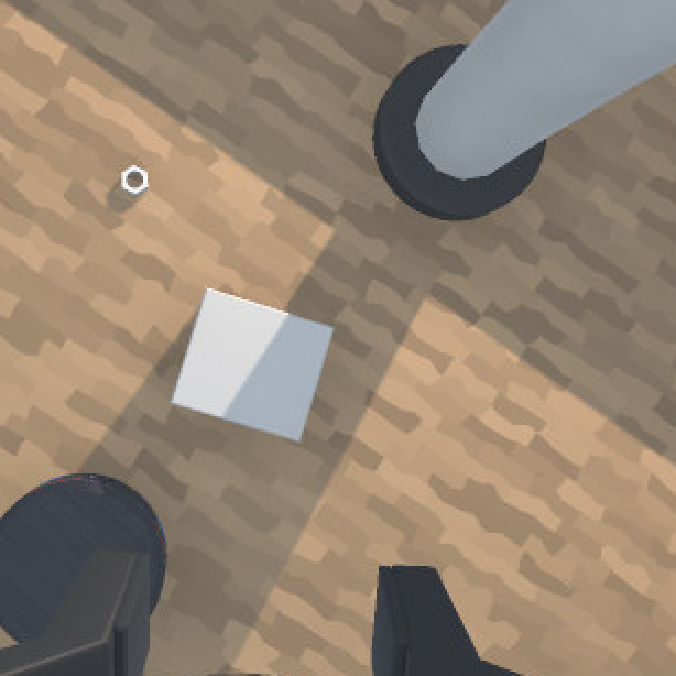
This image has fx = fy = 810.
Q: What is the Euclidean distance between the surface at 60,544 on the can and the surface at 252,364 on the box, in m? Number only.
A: 0.125
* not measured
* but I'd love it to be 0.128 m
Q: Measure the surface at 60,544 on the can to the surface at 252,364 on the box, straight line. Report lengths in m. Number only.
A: 0.125
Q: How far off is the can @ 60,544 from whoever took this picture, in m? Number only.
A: 0.371
